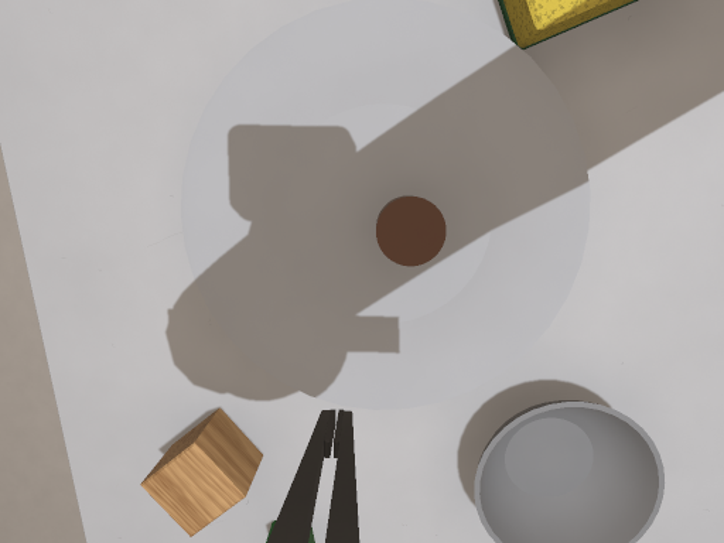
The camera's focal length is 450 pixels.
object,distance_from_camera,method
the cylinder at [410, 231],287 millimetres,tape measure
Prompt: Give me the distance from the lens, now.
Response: 287 millimetres.

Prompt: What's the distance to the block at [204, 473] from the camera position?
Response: 310 millimetres.

